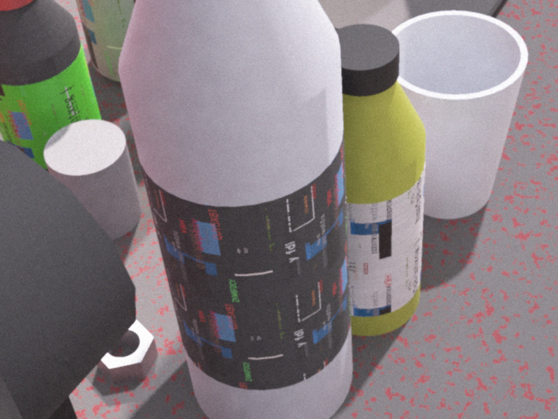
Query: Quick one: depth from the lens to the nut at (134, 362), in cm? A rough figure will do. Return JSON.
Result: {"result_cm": 47}
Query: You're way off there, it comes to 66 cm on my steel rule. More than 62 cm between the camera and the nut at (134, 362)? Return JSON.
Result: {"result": true}
